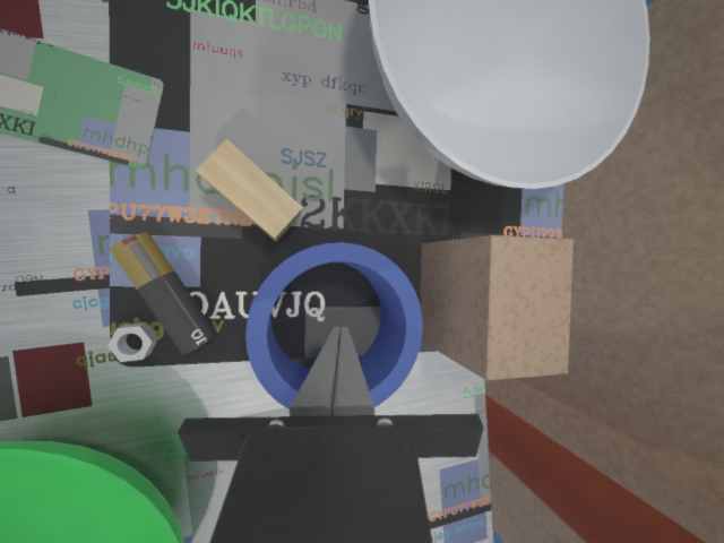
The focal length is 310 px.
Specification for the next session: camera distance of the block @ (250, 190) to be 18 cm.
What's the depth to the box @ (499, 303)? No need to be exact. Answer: 15 cm
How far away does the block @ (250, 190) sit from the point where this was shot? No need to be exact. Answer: 17 cm
